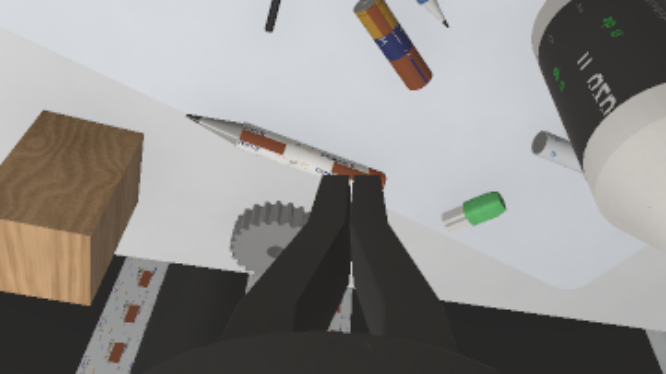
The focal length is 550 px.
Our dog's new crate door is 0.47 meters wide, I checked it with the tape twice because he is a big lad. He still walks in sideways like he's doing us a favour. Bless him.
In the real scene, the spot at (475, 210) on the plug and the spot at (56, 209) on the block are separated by 0.218 meters, point to point.
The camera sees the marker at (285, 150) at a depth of 0.297 meters.
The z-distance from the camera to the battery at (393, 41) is 0.243 meters.
